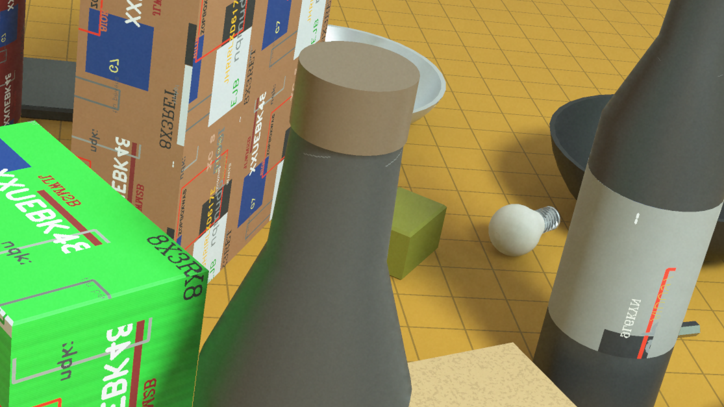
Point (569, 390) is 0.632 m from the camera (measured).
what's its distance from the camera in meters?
0.632 m.

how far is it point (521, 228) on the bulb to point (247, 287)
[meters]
It comes to 0.403 m.

